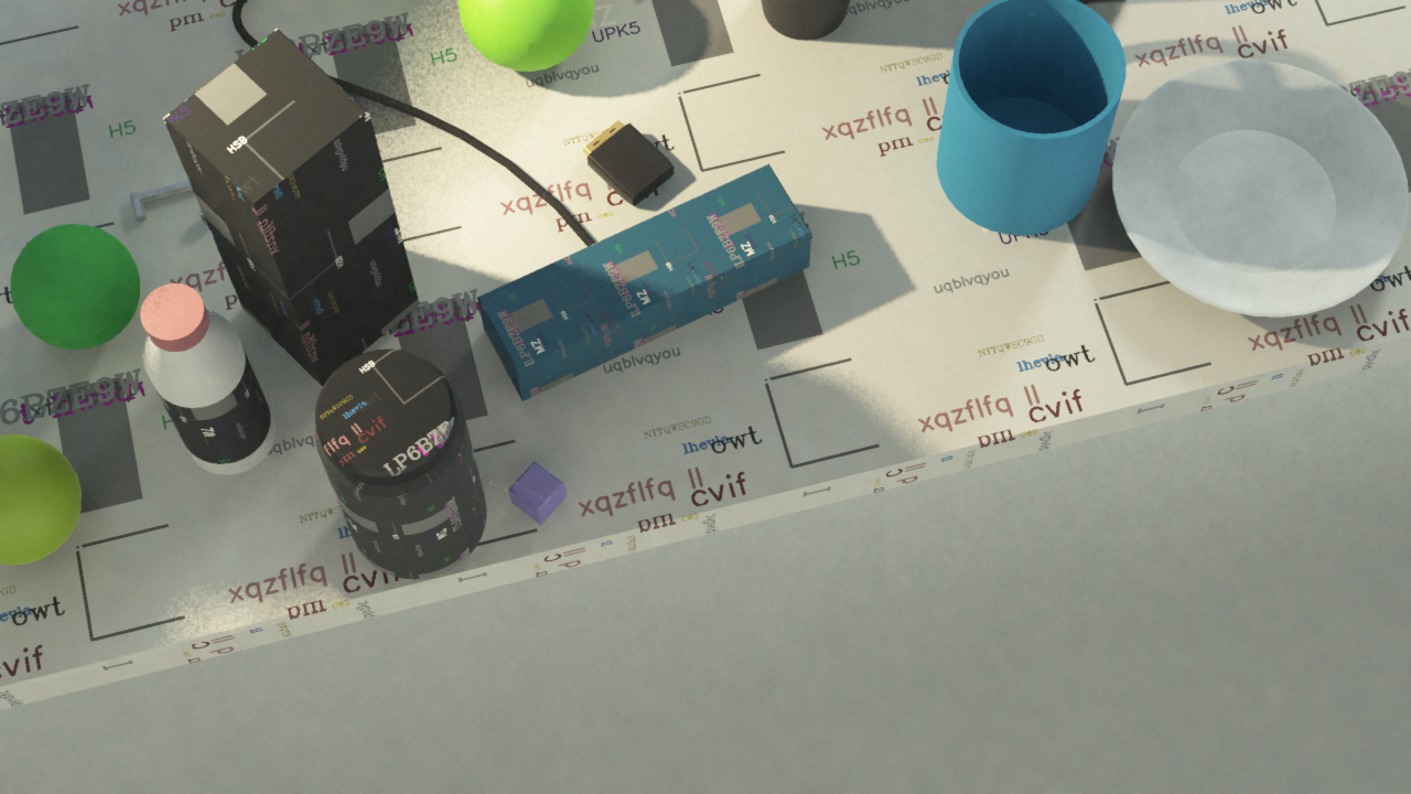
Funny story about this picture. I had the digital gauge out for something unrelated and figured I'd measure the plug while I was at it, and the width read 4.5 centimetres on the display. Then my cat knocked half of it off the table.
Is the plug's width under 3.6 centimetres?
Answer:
no
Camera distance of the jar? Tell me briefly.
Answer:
109.8 centimetres.
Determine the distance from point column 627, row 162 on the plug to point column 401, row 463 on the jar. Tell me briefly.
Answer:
Straight line: 28.6 centimetres.
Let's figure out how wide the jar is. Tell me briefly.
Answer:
6.9 centimetres wide.
